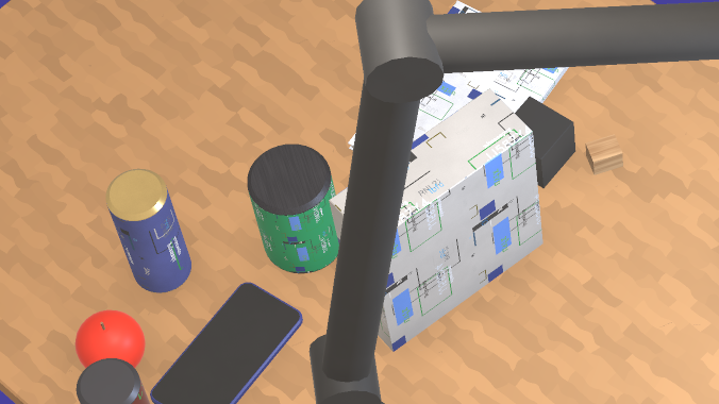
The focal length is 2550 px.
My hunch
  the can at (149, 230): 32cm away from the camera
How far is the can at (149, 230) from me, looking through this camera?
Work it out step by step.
Actual size ≈ 5.2 cm
Edges: (120, 240), (177, 221)
Size in pixels = √((177 − 120)² + (240 − 221)²) = 60 px
Depth = focal length × actual size / size in pixels = 2550 × 5.2 / 60 = 221.0 cm
